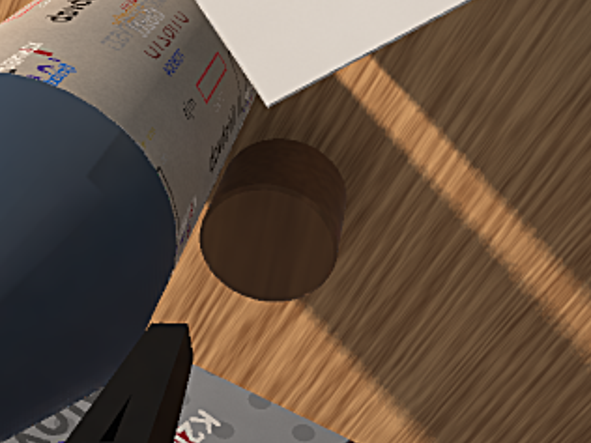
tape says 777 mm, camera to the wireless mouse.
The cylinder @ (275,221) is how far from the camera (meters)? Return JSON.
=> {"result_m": 0.262}
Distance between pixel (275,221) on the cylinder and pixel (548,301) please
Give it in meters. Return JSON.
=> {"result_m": 0.11}
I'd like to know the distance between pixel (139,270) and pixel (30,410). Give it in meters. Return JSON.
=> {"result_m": 0.028}
